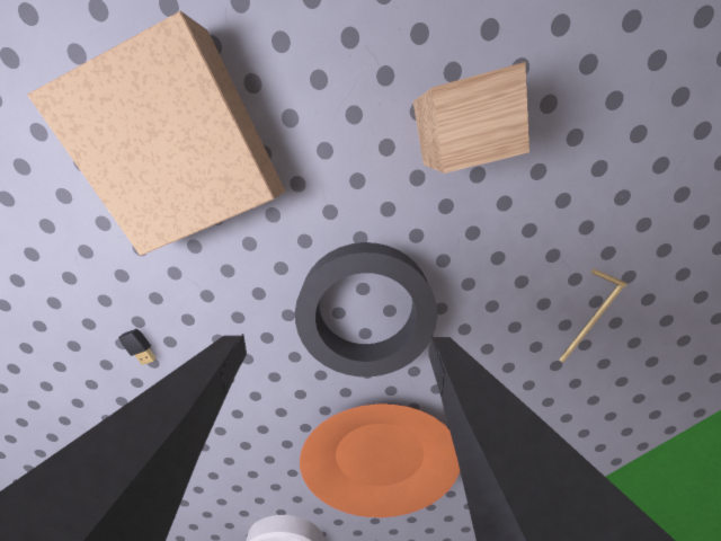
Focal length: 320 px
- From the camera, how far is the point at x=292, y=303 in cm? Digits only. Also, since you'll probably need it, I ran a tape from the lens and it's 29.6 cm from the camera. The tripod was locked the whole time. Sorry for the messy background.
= 29.6
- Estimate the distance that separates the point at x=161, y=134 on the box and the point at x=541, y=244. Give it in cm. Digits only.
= 29.7
